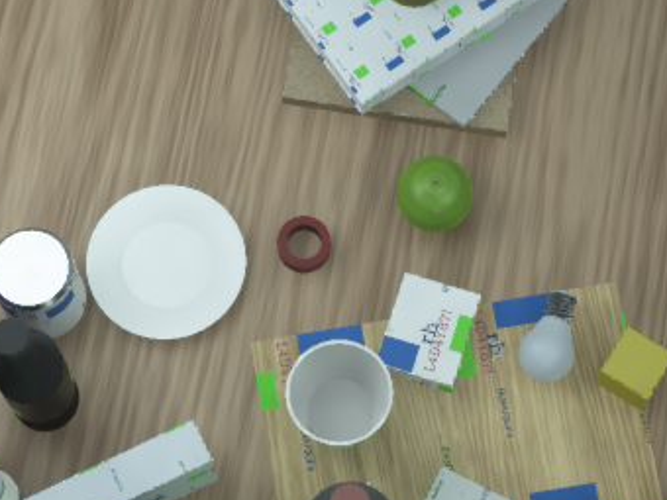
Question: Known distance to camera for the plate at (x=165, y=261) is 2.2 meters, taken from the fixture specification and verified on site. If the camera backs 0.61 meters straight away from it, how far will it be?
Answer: 2.81 meters.

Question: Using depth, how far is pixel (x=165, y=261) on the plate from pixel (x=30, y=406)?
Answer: 0.21 meters.

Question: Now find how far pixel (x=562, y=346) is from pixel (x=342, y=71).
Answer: 0.32 meters.

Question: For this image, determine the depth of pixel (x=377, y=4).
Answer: 2.21 meters.

